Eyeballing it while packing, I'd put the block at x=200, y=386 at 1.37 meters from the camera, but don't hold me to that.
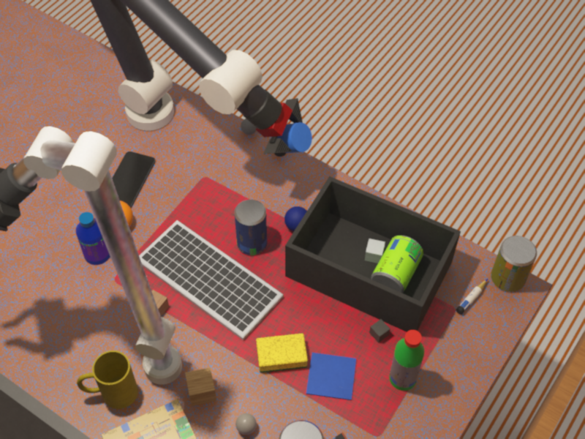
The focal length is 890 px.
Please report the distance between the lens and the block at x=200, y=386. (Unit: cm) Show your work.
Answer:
True size ≈ 4.8 cm
Edges: (188, 389), (213, 384)
Apparent size = sqrt((213 - 188)^2 + (389 - 384)^2) = 25 px
Distance = focal length * true size / apparent size = 890 * 4.8 / 25 = 170.9 cm
